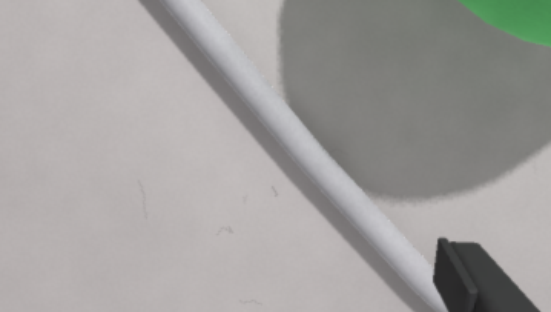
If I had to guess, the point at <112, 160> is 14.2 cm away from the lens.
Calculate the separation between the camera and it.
19.7 cm
